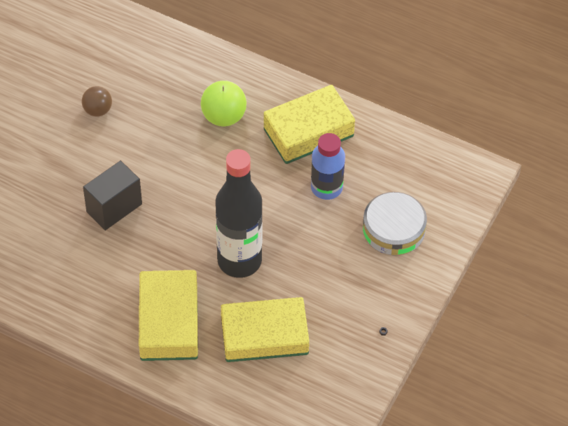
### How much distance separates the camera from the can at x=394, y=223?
Approximately 2.41 m.

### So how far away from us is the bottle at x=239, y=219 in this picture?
Roughly 2.28 m.

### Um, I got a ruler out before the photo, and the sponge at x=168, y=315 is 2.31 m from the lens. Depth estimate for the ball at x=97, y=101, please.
The camera is 2.5 m from the ball at x=97, y=101.

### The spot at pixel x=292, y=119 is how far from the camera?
The depth is 2.48 m.

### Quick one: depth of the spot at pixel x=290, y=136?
The depth is 2.47 m.

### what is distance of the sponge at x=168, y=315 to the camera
I'll go with the given 2.31 m.

